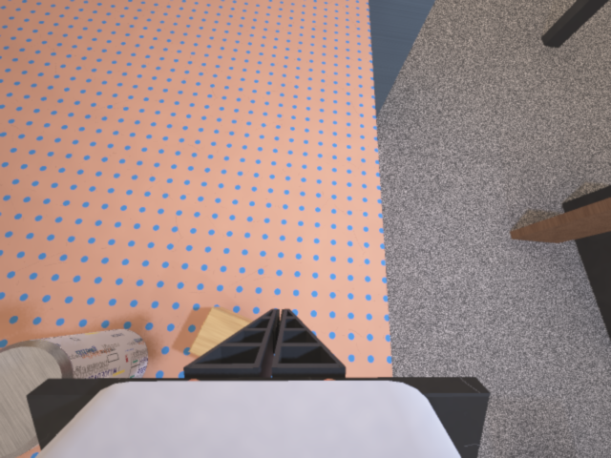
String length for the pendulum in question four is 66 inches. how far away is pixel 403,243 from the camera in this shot The depth is 45.5 inches.
